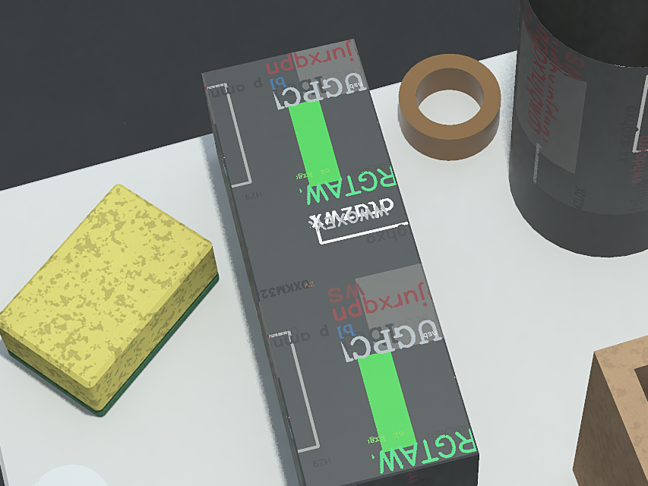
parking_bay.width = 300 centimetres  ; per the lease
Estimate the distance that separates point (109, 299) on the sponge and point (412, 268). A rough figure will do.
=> 14 centimetres.
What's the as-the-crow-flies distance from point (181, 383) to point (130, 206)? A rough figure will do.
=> 8 centimetres.
